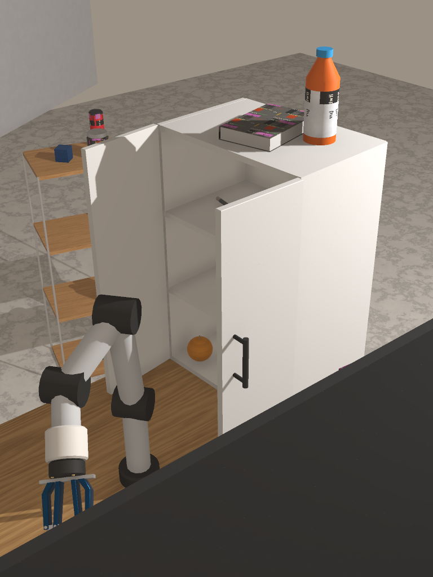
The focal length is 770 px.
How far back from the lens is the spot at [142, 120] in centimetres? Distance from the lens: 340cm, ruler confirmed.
The camera is 340 centimeters from the spot at [142, 120].
